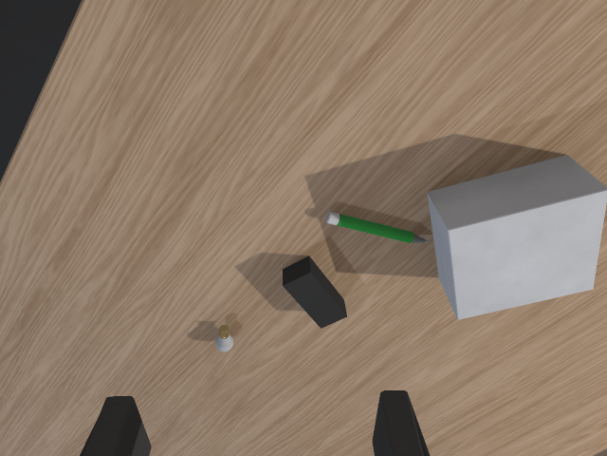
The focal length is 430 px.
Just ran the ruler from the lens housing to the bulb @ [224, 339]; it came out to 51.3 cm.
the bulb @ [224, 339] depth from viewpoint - 51.3 cm
